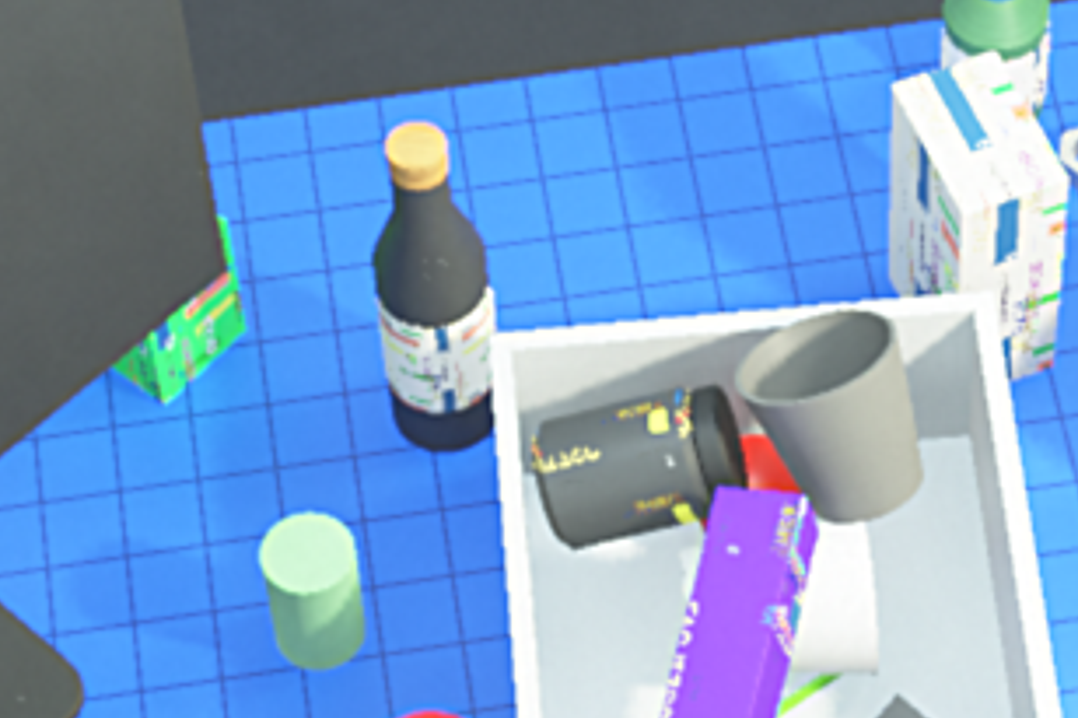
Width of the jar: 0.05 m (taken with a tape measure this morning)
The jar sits 1.67 m from the camera.
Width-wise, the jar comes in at 0.05 m.
